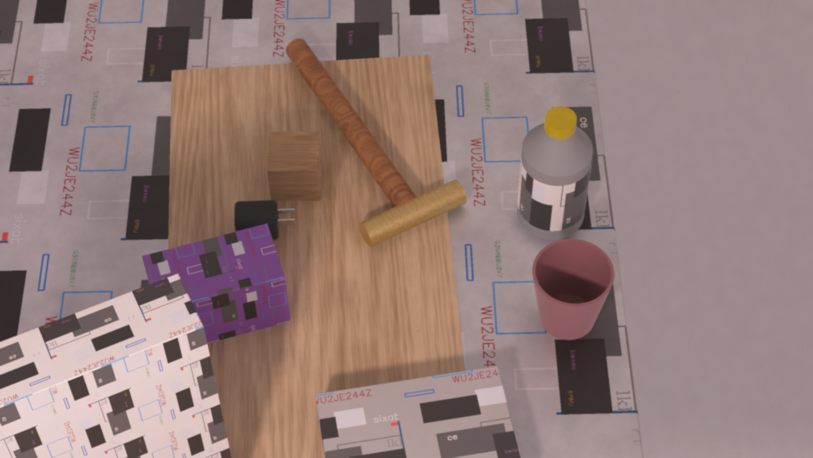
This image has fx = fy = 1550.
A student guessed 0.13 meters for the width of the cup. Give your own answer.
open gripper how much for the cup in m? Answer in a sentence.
For the cup, the width is 0.08 meters.
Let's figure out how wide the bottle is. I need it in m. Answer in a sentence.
In reality, the bottle is 0.07 meters wide.
